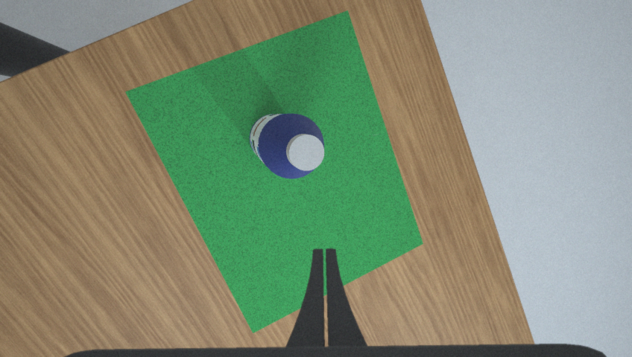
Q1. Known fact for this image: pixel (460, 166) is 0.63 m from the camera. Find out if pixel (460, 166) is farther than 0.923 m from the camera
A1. No

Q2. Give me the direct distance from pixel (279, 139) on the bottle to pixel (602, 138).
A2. Approx. 2.367 m

